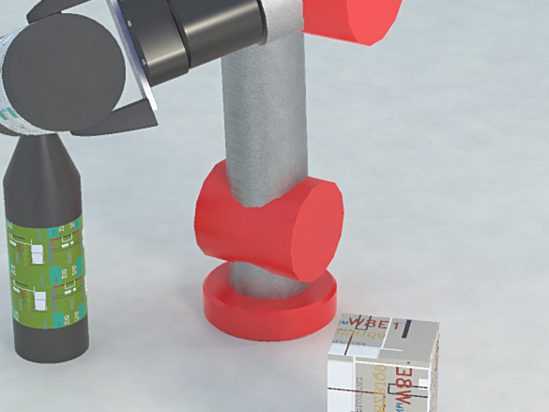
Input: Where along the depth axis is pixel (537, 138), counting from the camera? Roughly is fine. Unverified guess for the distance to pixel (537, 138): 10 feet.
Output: 8 feet
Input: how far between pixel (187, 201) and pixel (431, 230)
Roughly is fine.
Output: 1 foot
